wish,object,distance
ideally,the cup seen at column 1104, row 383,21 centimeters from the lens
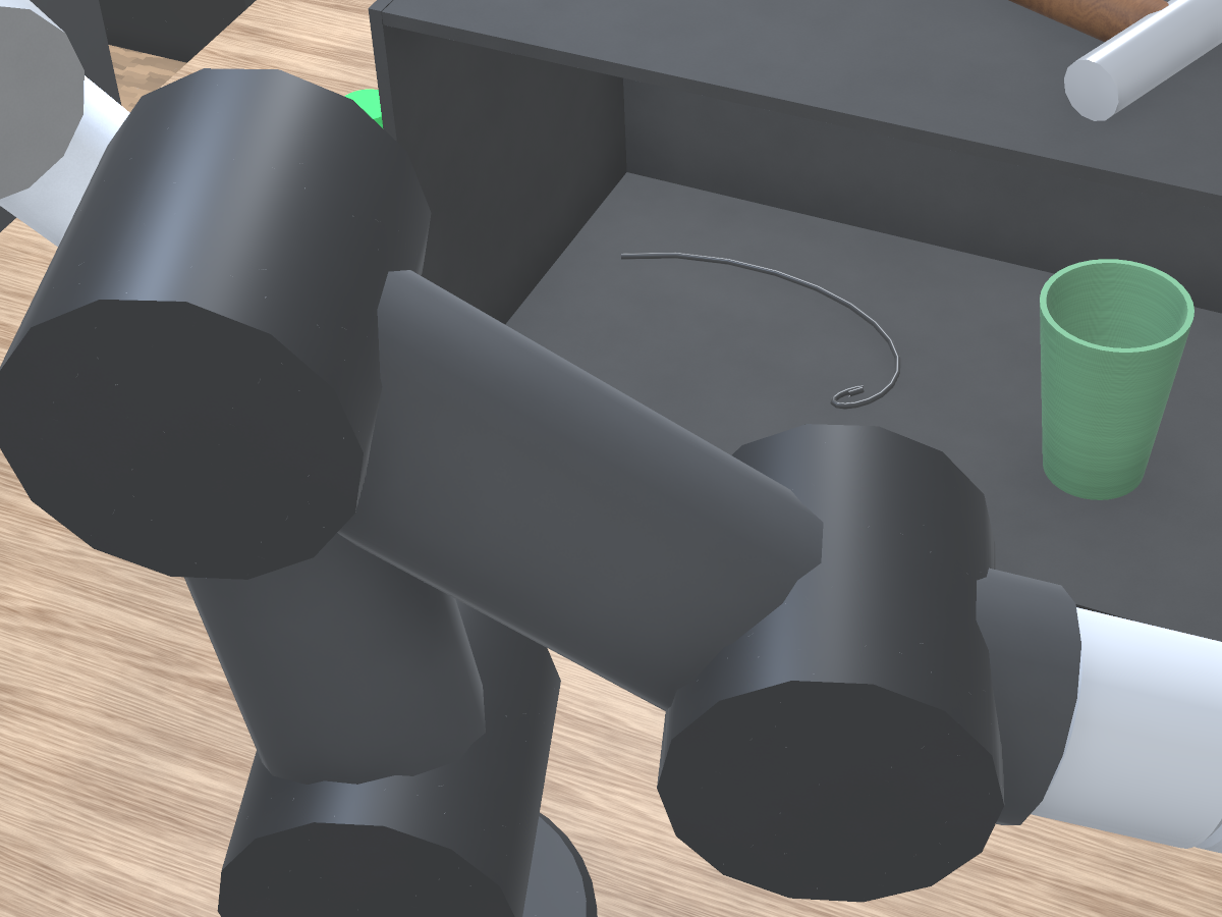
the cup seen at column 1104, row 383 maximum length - 12 centimeters.
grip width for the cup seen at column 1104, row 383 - 6 centimeters.
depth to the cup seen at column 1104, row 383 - 102 centimeters.
